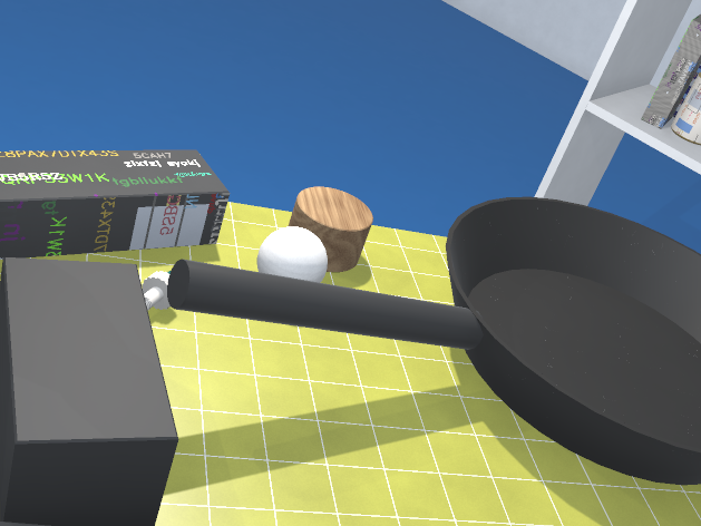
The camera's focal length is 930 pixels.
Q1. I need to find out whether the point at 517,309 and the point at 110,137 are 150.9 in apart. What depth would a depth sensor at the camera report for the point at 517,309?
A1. ~23.2 in.

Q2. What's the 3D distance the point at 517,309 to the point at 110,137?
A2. ~74.9 in.

